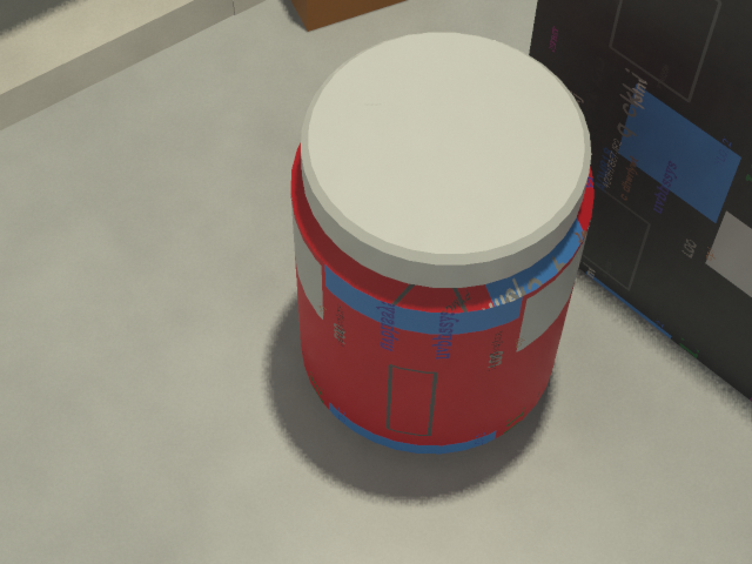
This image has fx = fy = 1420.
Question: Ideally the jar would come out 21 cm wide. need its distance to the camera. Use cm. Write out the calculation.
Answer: Real size ~ 8.0 cm
Edge pixels: (292, 206), (574, 277)
Apparent size = sqrt((574 - 292)**2 + (277 - 206)**2) = 291 px
Distance = focal length * real size / apparent size = 1420 * 8.0 / 291 = 39.0 cm
